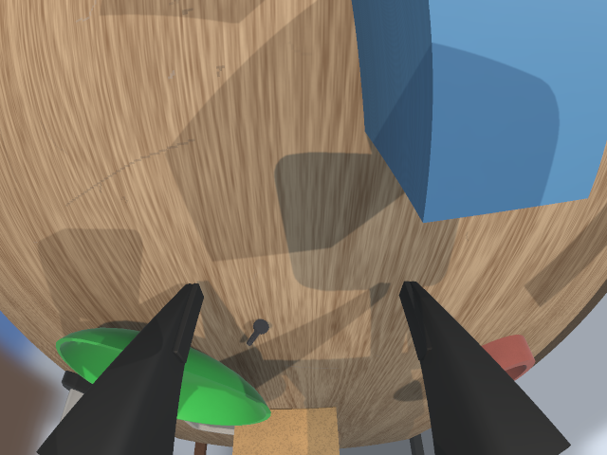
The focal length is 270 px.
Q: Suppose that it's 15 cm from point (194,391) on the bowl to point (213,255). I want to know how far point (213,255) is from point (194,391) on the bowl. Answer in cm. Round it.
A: 15 cm
